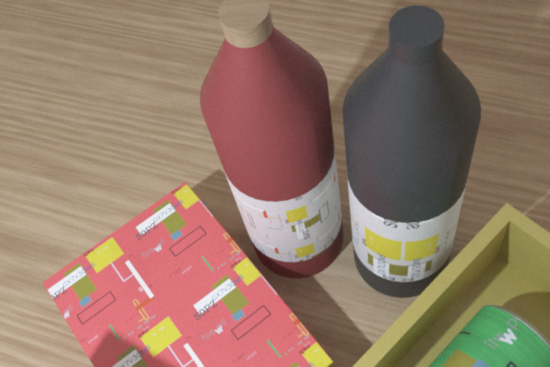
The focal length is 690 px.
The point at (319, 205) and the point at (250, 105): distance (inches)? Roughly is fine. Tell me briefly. Around 5 in, point to point.
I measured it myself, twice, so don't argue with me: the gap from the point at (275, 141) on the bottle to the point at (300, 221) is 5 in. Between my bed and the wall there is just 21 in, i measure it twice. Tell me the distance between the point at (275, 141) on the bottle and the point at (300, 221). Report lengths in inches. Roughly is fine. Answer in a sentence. I get 5 in.
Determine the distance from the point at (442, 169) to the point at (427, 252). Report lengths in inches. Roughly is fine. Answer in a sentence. It comes to 5 in.
